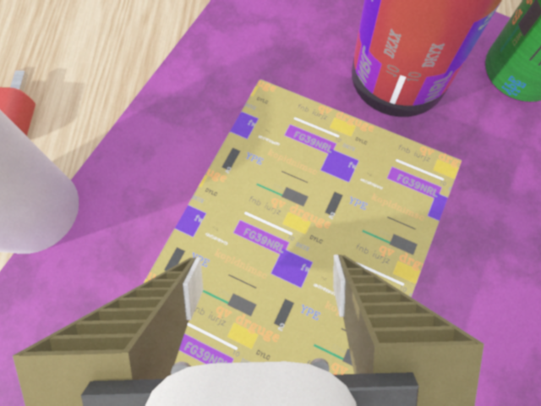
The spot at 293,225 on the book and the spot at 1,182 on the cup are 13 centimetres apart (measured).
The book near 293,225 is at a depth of 20.8 centimetres.
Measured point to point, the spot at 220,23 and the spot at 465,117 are 17.9 centimetres apart.
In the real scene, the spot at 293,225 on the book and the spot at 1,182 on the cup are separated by 13 centimetres, point to point.
